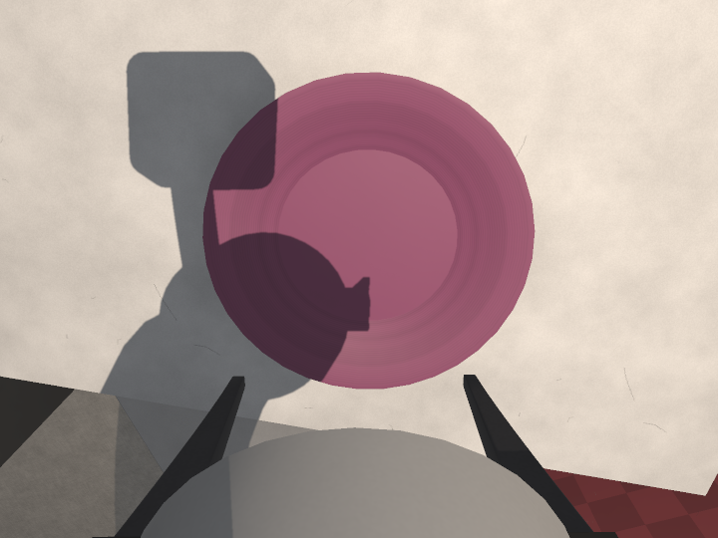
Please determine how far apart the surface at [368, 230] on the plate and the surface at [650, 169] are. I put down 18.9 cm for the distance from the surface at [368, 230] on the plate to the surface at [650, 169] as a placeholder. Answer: Close to 15.7 cm.
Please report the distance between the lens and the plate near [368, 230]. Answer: The depth is 29.5 cm.
